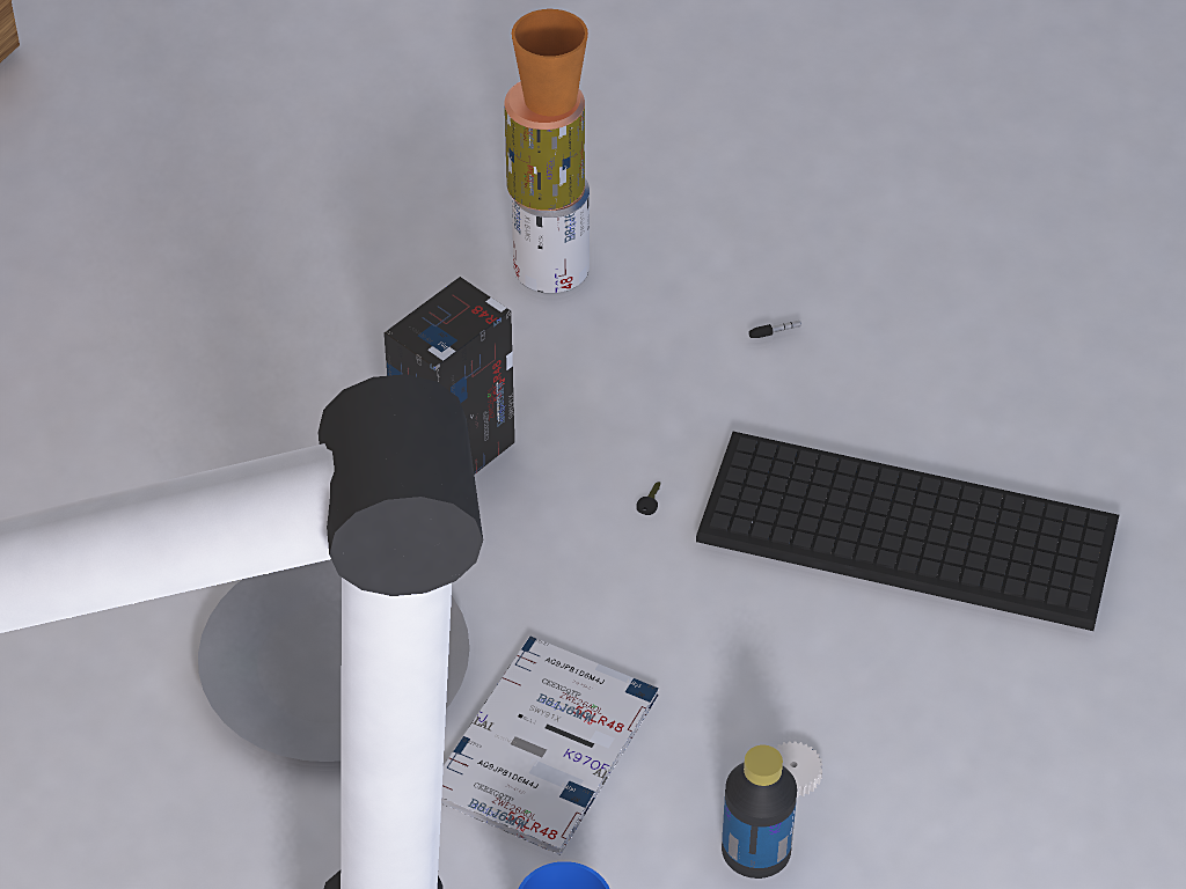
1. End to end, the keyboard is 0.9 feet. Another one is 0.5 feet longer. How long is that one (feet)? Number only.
1.4
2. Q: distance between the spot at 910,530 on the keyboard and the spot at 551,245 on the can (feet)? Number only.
1.1
